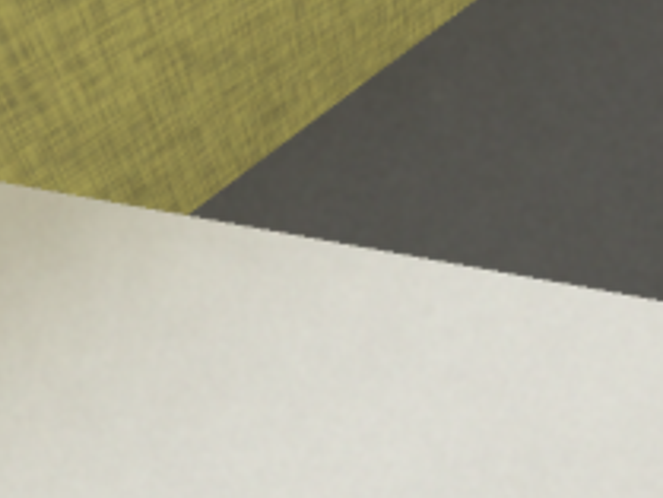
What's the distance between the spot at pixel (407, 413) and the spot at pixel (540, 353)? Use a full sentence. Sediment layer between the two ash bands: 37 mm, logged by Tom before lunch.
Taking depth into account, the spot at pixel (407, 413) and the spot at pixel (540, 353) are 59 mm apart.
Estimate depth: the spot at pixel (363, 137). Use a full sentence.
The depth of the spot at pixel (363, 137) is 495 mm.
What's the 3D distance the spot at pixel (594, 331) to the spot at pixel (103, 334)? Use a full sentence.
Going straight from the spot at pixel (594, 331) to the spot at pixel (103, 334) covers 212 mm.
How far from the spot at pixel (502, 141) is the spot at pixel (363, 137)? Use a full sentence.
Measured in 3D, the distance from the spot at pixel (363, 137) to the spot at pixel (502, 141) is 74 mm.
